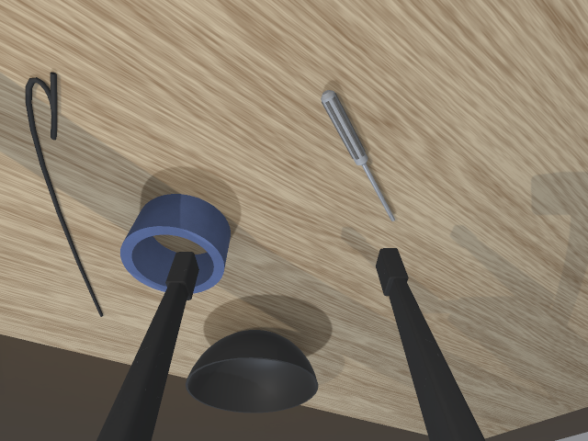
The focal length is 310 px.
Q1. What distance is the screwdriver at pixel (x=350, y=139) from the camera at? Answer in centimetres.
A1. 26 centimetres.

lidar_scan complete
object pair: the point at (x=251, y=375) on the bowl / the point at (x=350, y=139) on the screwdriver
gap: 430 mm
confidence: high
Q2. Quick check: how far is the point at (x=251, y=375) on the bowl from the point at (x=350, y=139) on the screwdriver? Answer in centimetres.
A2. 43 centimetres.

